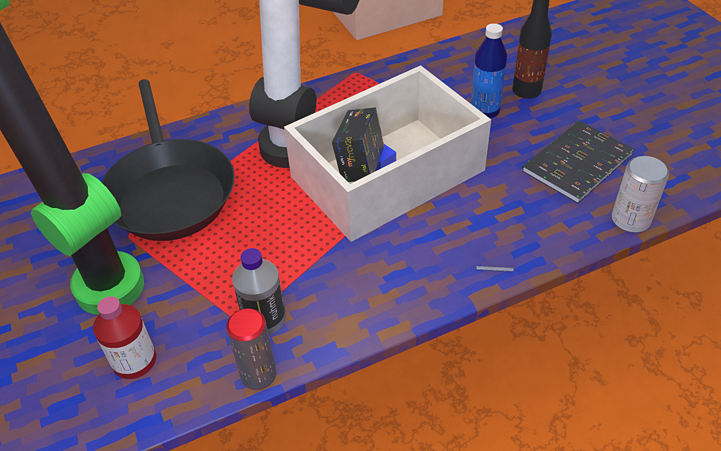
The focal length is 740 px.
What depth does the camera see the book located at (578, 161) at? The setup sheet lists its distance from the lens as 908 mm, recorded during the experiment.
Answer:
908 mm
